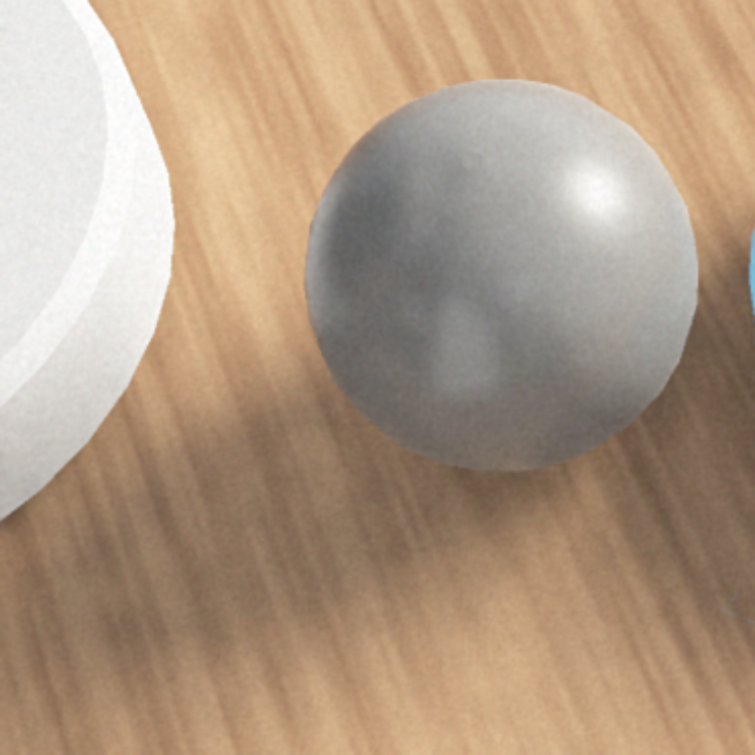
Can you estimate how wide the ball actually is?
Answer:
6.4 centimetres
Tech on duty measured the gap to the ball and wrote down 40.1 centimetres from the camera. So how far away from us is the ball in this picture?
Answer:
40.1 centimetres
